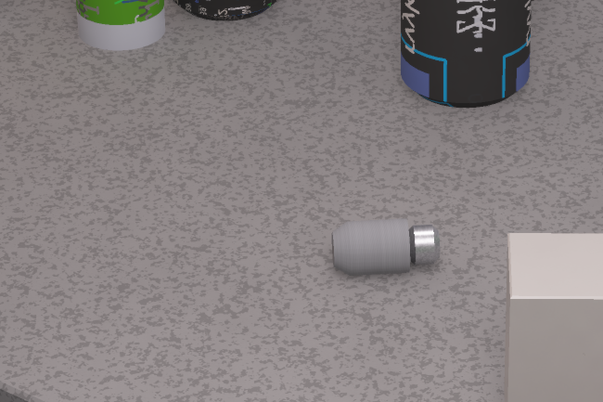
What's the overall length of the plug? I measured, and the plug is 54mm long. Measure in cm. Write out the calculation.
True size ≈ 5.4 cm, as given
So the length is 5.4 cm.
